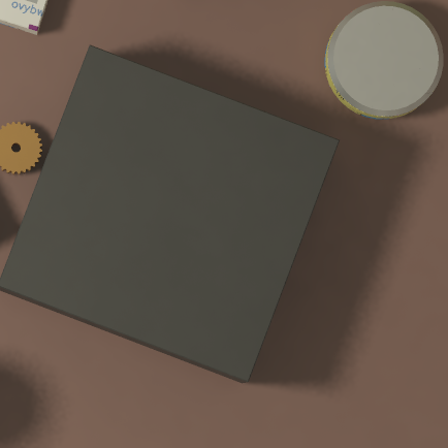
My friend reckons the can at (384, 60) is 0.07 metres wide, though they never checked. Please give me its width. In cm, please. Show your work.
Distance from the camera: about 267.9 cm
Edges: (340, 22), (427, 97)
Apparent span = sqrt((427 - 340)^2 + (97 - 22)^2) = 115 px
Focal length: about 3660 px
Physical span = distance from the camera * apparent span / focal length = 267.9 * 115 / 3660 = 8.4 cm
